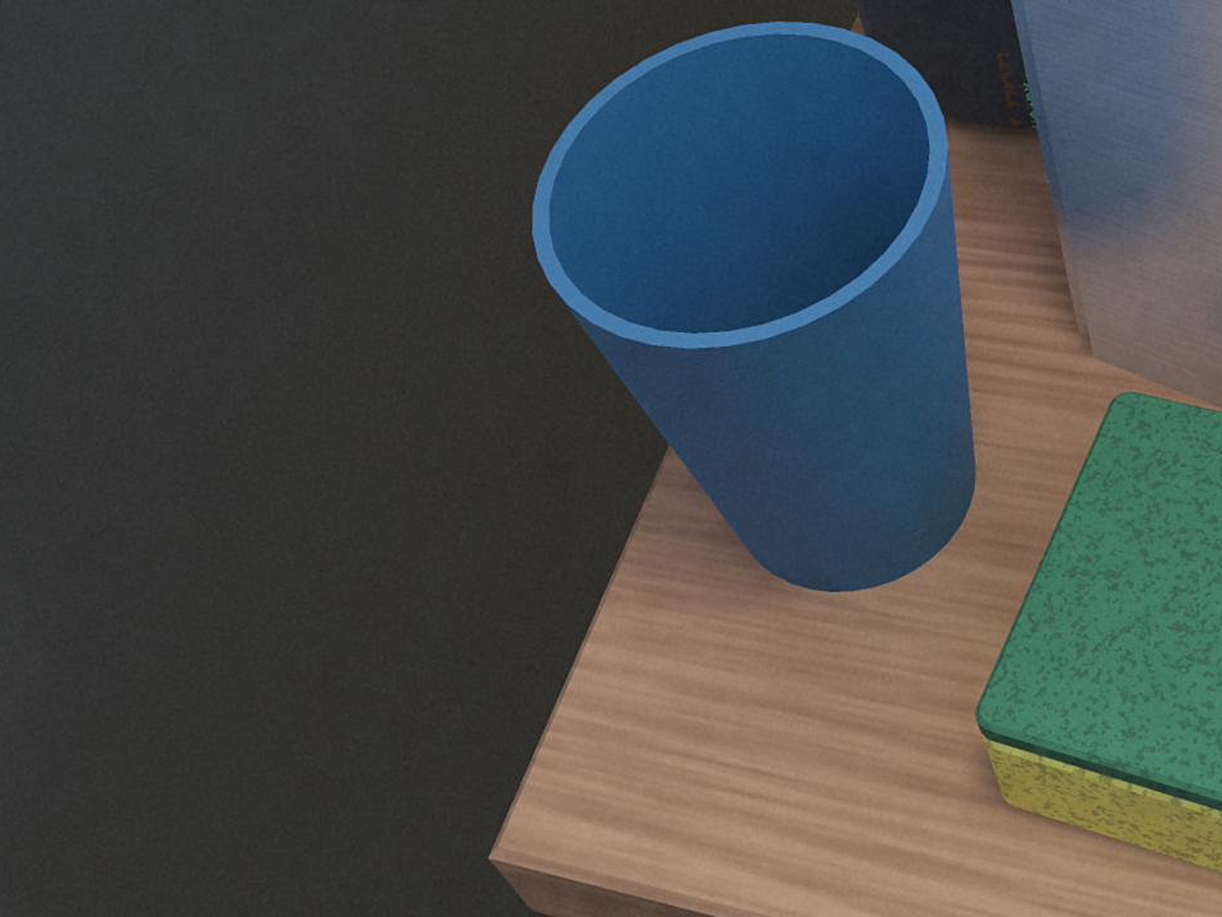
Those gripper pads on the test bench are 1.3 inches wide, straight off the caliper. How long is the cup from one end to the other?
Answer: 4.2 inches
